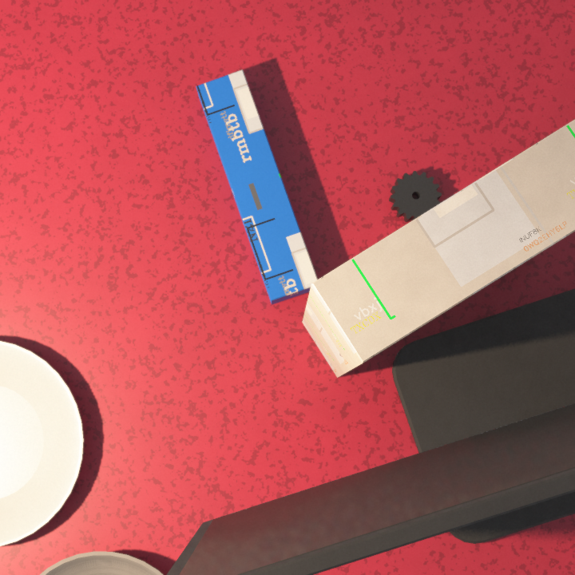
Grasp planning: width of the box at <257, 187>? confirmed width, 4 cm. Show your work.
Actual size = 4.0 cm (given)
Answer: 4.0 cm
